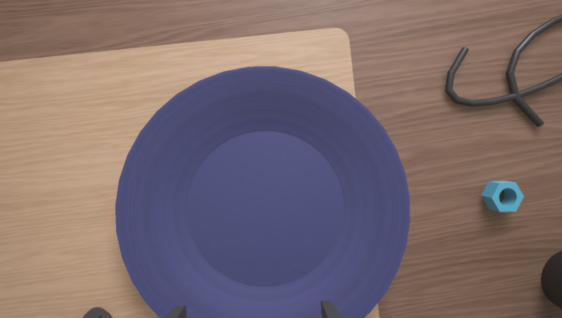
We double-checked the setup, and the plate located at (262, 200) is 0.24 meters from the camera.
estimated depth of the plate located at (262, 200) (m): 0.24
